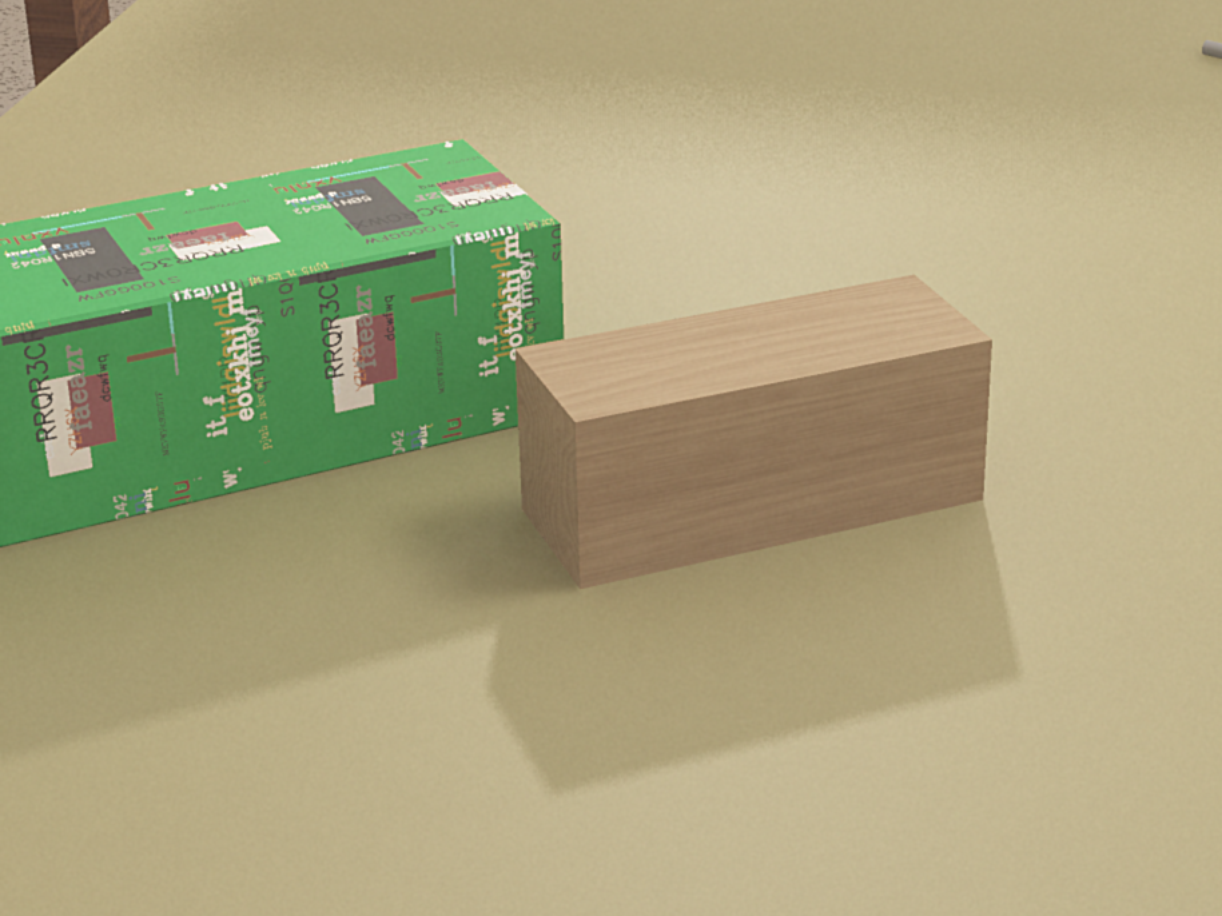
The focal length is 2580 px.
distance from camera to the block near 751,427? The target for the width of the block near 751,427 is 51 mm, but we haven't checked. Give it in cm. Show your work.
Actual span ~ 4.4 cm
Edge pixels: (735, 307), (779, 543)
Span in pixels = sqrt((779 - 735)**2 + (543 - 307)**2) = 240 px
Distance = focal length * actual span / span in pixels = 2580 * 4.4 / 240 = 47.3 cm
